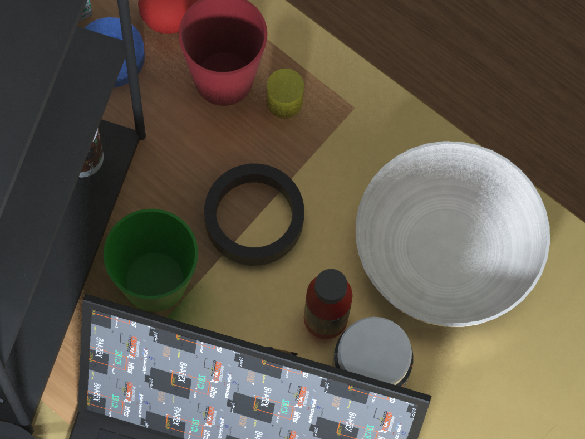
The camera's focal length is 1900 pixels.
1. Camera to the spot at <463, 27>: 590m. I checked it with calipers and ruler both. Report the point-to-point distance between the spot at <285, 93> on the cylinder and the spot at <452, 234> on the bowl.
0.22m
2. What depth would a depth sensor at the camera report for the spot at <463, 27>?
590m can't be right. It looks like about 2.98m.
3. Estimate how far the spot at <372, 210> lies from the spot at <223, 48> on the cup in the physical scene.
0.23m
